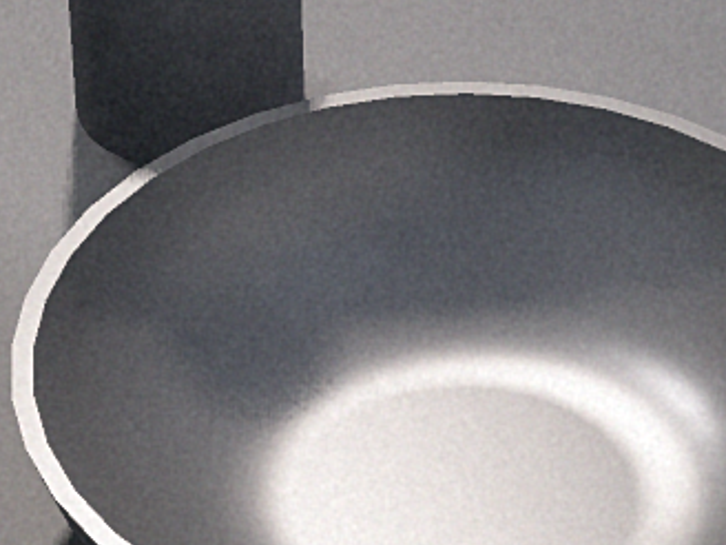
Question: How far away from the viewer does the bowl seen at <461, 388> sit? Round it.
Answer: About 68 centimetres from the camera.

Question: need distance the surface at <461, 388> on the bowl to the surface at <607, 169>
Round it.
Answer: Estimated: 4 centimetres.

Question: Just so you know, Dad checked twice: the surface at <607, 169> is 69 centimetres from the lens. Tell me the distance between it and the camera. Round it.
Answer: According to the information above, 69 centimetres.

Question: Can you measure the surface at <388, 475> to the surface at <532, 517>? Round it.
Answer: I get 2 centimetres.

